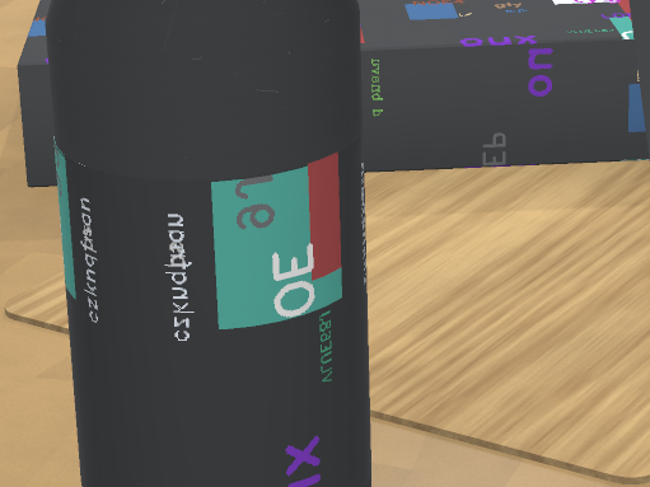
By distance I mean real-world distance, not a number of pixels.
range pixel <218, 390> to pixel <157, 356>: 13 mm.
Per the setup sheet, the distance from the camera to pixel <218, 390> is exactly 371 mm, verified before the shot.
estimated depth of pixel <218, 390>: 371 mm.
